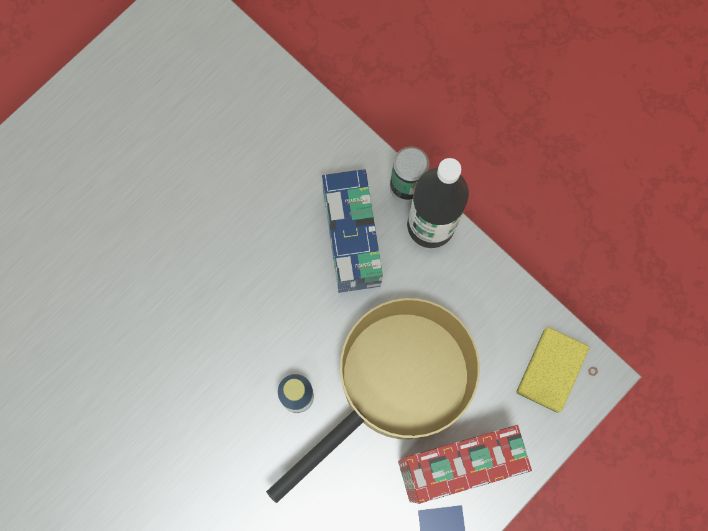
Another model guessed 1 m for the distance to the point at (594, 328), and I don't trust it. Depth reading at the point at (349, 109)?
1.74 m.

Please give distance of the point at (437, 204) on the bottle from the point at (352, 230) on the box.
0.17 m.

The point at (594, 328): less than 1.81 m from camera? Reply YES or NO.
NO.

